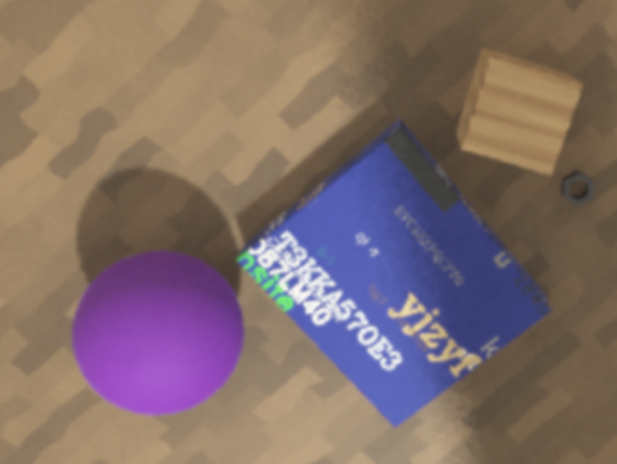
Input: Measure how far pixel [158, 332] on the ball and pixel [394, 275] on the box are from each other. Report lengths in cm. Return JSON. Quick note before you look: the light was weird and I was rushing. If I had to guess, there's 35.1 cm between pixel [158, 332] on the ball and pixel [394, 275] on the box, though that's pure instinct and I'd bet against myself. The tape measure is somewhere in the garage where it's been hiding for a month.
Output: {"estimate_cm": 9.7}
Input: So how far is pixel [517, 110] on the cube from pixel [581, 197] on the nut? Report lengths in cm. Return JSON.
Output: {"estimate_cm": 6.3}
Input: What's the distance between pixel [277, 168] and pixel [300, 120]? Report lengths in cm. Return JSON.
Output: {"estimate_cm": 2.3}
